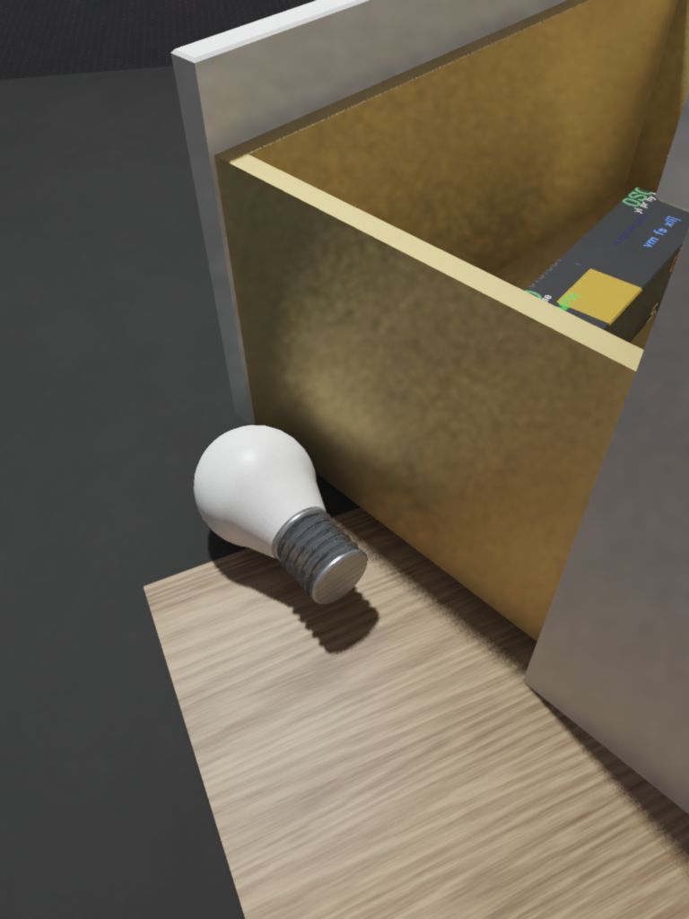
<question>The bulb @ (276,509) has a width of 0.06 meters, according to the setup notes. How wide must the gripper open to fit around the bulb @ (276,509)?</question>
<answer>It's 0.06 meters.</answer>
